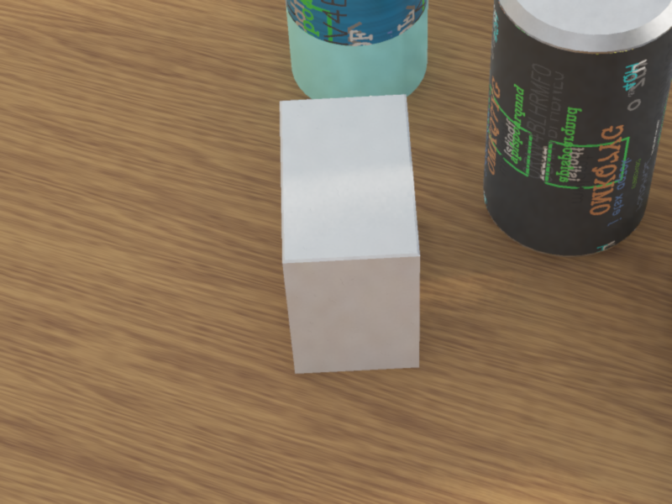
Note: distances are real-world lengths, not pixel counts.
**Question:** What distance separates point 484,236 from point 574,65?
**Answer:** 11.4 cm.

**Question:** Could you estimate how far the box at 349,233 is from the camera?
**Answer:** 52.1 cm.

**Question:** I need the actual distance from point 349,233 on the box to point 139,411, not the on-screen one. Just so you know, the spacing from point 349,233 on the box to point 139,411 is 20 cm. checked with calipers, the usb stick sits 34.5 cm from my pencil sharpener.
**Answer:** 20 cm.

